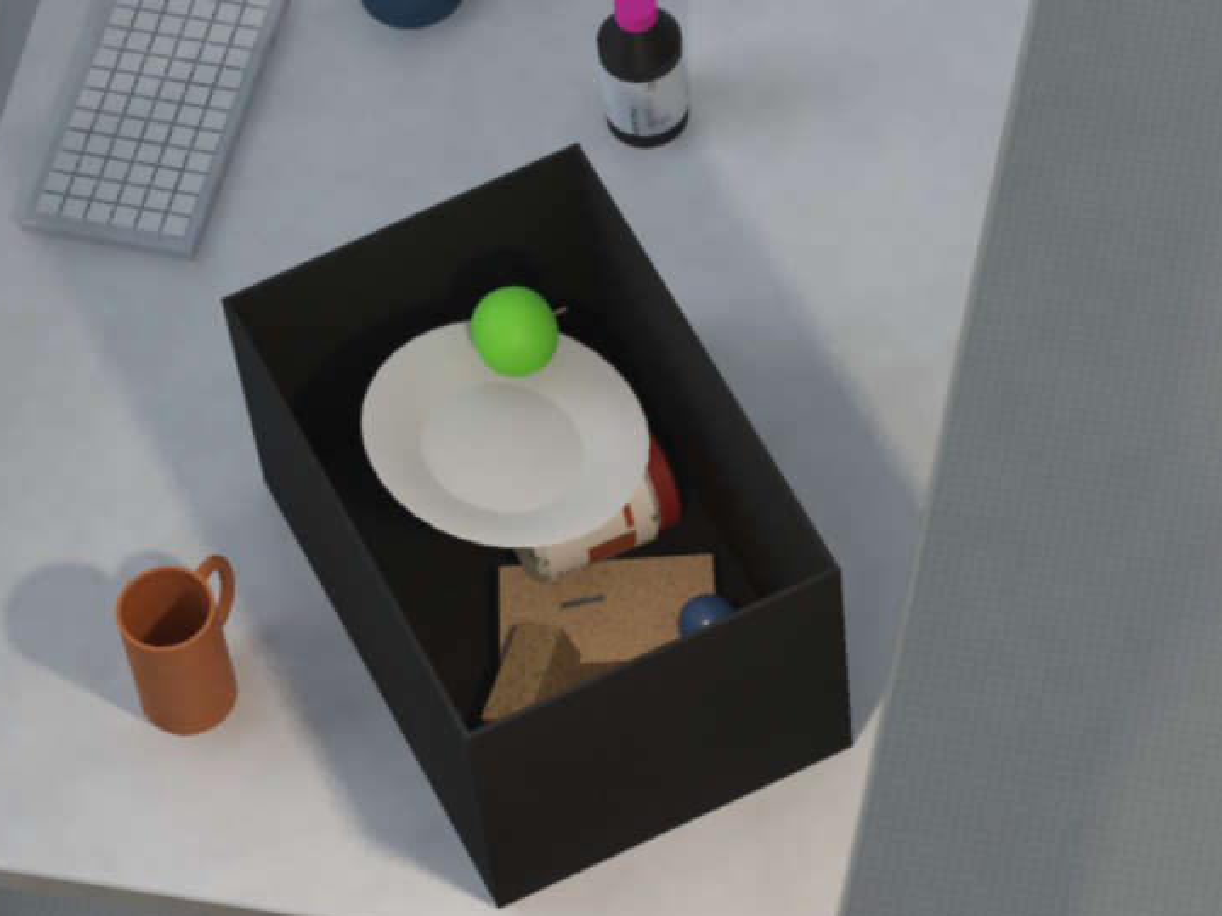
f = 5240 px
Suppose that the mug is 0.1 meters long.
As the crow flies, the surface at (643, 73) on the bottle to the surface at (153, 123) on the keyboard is 0.3 meters.
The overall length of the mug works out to 0.1 meters.
